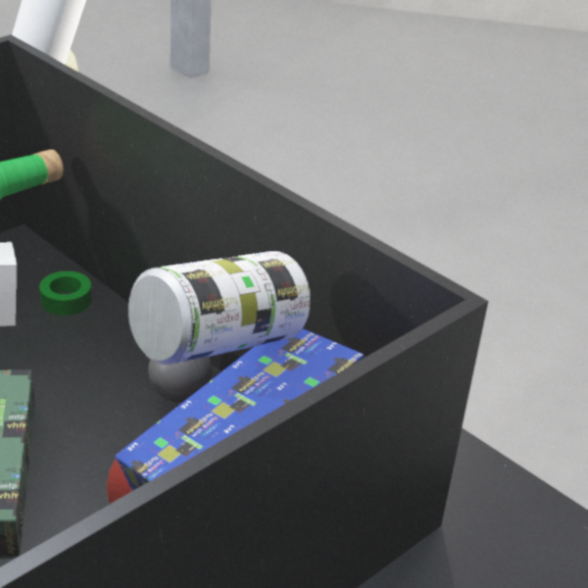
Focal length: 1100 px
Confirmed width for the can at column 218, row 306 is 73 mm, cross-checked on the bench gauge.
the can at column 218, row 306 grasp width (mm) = 73
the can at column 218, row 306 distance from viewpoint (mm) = 835
